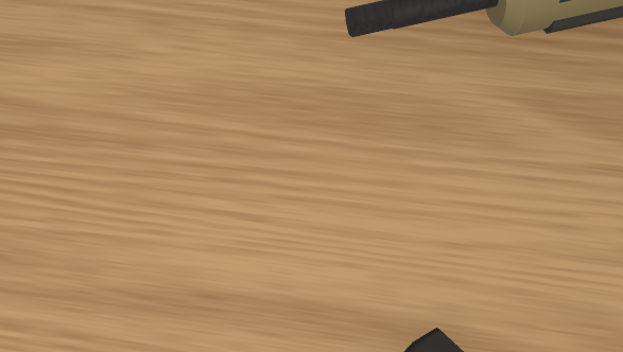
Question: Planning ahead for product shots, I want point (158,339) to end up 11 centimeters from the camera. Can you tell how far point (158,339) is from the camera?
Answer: Around 13.4 centimeters

